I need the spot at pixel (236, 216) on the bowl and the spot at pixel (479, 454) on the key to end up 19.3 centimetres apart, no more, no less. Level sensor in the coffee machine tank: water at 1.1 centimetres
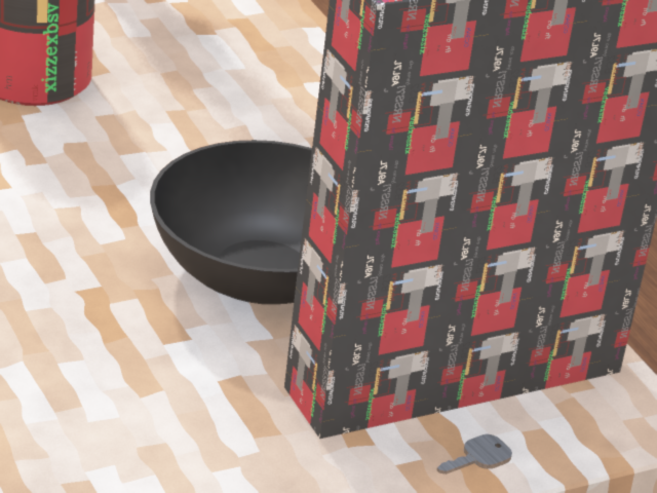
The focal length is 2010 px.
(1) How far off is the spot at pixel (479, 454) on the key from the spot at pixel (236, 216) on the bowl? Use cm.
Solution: Roughly 26.8 centimetres.
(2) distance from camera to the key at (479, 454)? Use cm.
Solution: It's 118.9 centimetres away.
